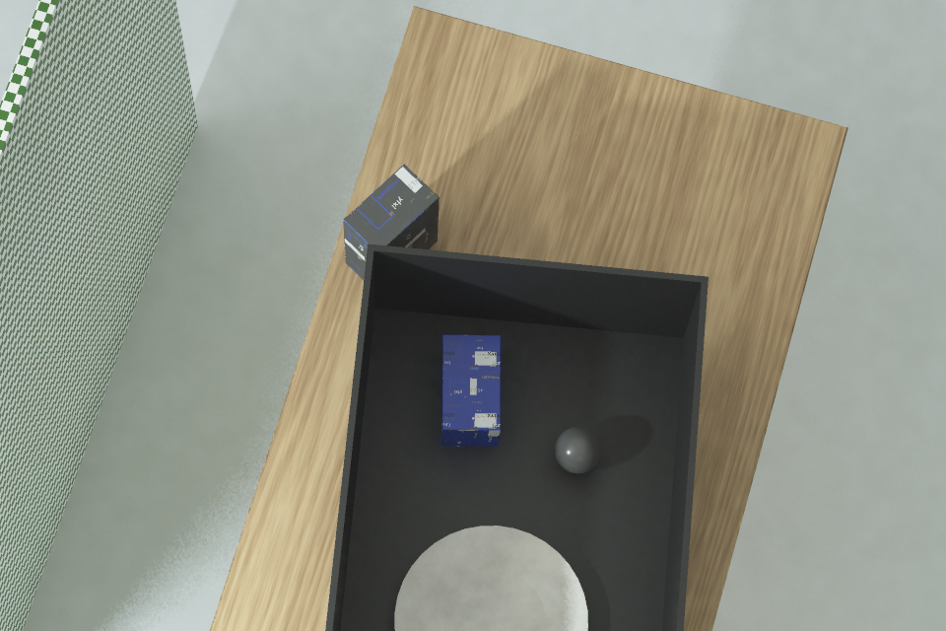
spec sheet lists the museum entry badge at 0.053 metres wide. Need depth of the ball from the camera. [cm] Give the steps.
Physical size ≈ 5.5 cm
Endpoints: (555, 450), (600, 450)
Size in pixels = 600 - 555 = 45 px
Focal length ≈ 2840 px
Depth = focal length * physical size / size in pixels = 2840 * 5.5 / 45 = 347.1 cm
